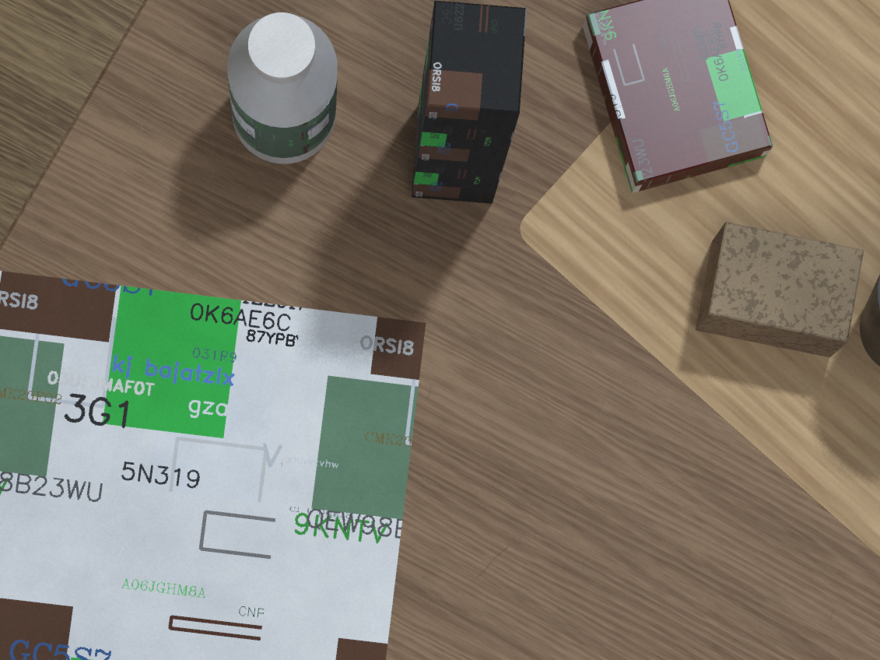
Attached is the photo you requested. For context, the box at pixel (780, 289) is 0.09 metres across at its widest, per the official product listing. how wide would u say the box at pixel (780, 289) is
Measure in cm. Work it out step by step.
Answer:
True span ~ 9.0 cm (from the question)
So the width is 9.0 cm.
